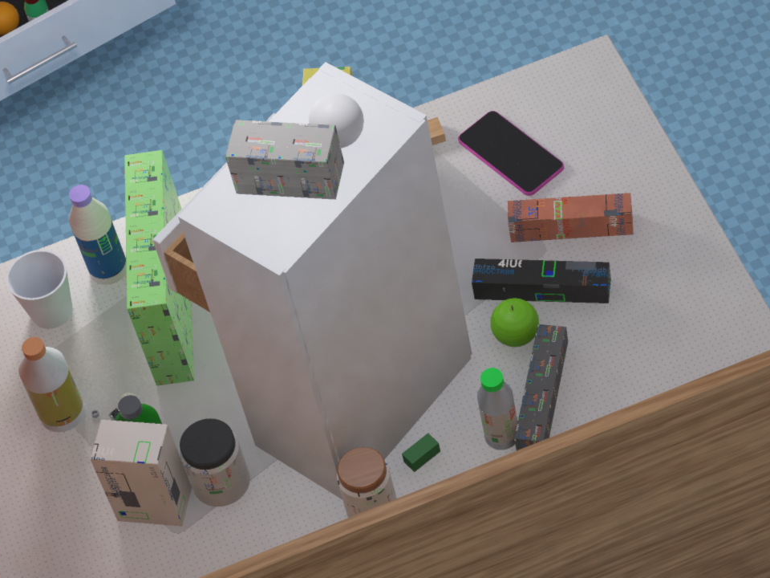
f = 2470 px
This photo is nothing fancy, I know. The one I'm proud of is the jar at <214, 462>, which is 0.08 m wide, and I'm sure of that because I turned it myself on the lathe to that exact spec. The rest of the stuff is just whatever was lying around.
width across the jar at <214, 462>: 0.08 m
